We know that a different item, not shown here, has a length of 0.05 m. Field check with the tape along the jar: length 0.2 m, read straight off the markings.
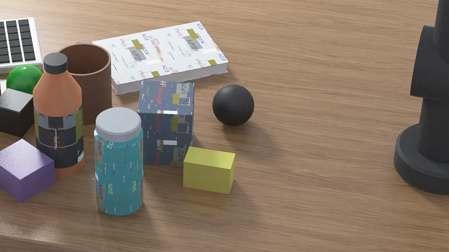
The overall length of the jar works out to 0.2 m.
